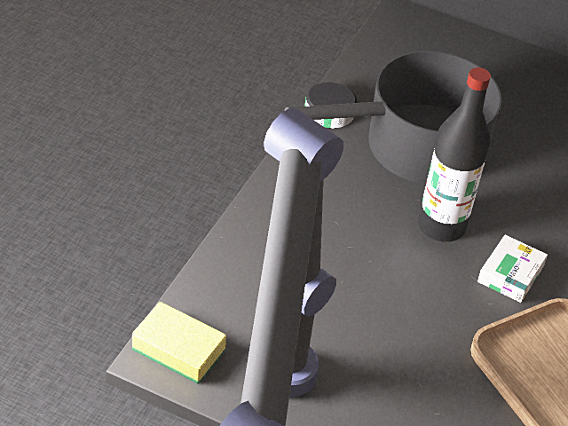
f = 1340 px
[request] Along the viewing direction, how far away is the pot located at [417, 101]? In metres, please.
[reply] 2.26m
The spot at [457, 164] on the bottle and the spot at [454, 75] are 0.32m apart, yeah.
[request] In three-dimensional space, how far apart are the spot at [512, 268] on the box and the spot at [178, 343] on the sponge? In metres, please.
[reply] 0.52m
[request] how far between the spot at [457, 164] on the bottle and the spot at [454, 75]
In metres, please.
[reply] 0.32m
